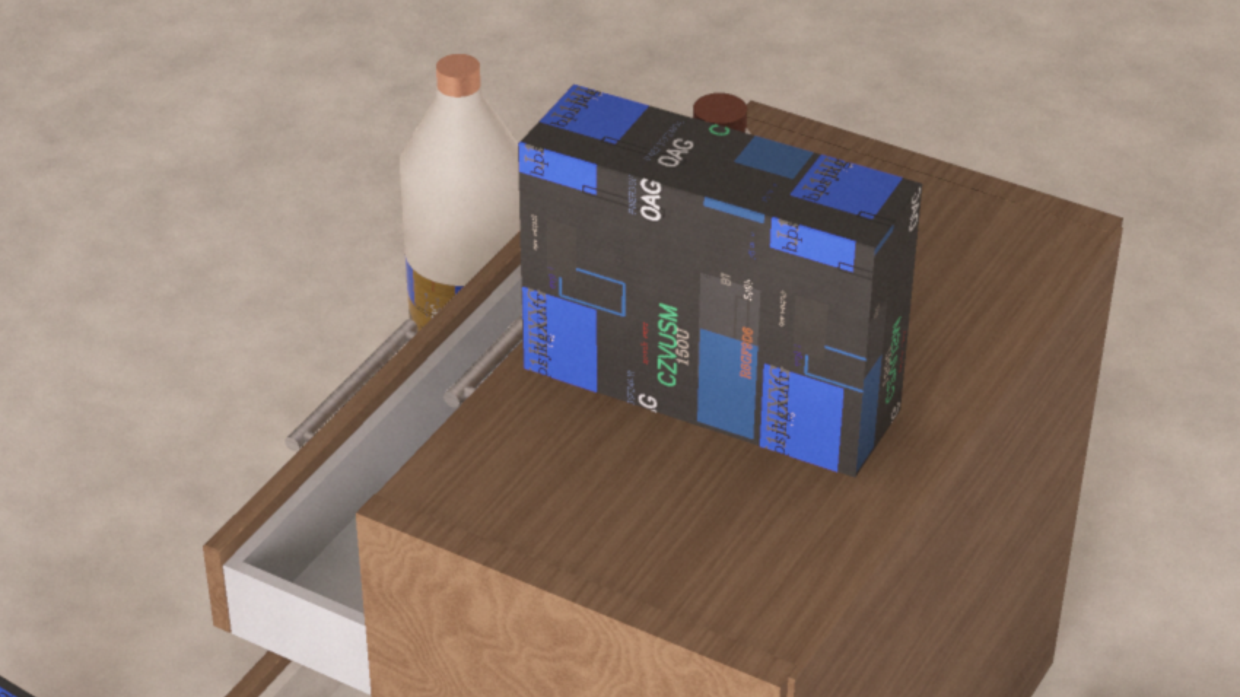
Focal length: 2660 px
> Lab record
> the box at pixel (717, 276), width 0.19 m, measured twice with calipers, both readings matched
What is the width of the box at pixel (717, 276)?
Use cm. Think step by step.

True size ≈ 19.0 cm (given)
Answer: 19.0 cm
